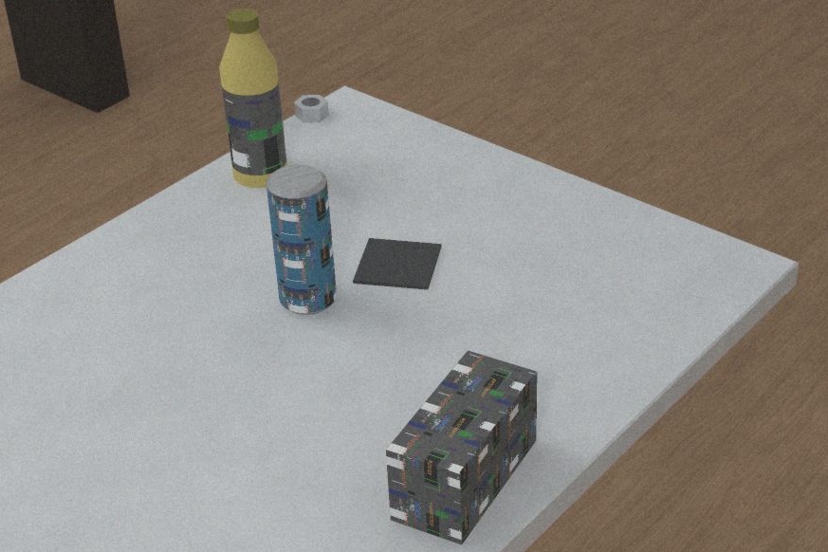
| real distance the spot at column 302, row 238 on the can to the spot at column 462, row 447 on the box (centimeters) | 30.4 |
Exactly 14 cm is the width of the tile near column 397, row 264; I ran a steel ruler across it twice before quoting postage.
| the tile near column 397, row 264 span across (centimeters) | 14 |
